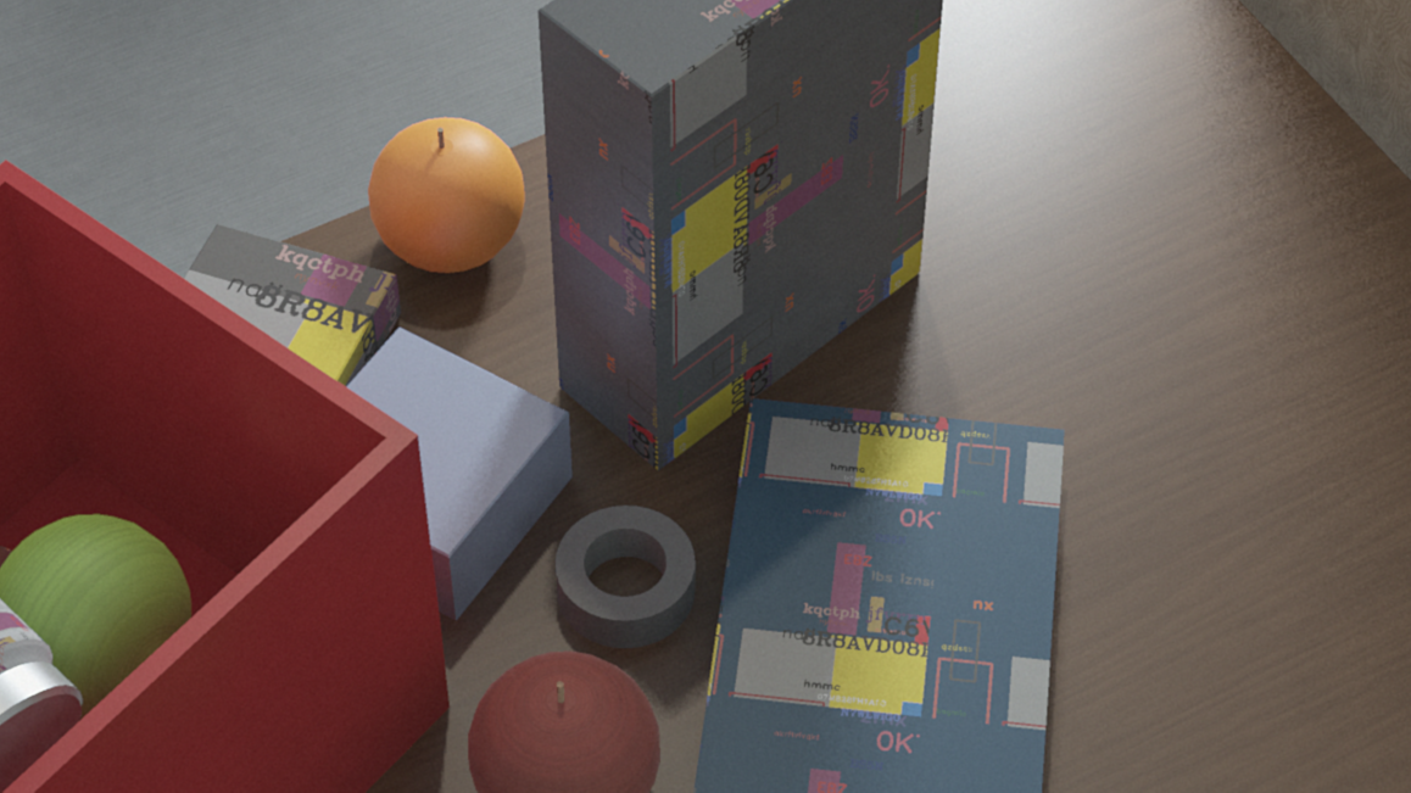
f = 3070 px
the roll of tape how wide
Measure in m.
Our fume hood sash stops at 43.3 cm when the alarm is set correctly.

0.053

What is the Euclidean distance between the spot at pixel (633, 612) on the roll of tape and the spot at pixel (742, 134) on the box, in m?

0.188

